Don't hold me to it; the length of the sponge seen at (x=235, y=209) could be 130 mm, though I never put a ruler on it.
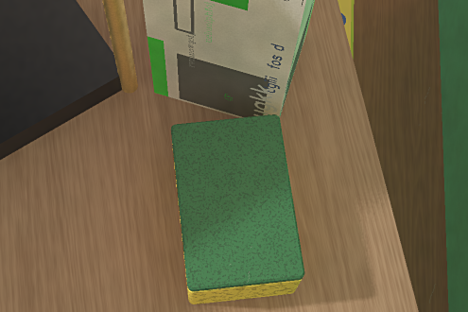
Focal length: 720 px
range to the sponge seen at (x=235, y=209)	357 mm
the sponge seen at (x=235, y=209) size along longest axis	92 mm
